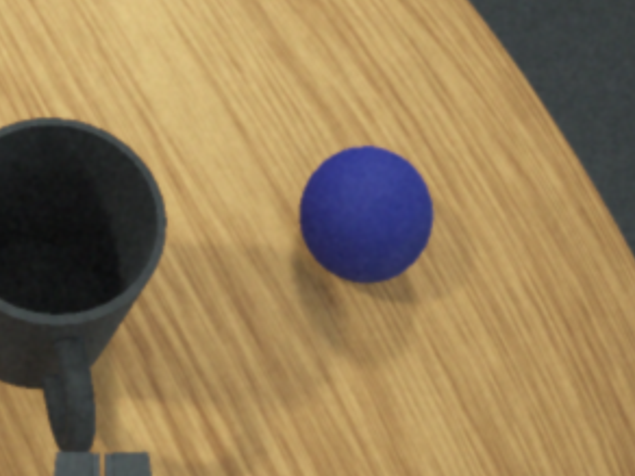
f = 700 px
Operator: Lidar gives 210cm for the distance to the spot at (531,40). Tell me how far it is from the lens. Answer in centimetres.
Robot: 210
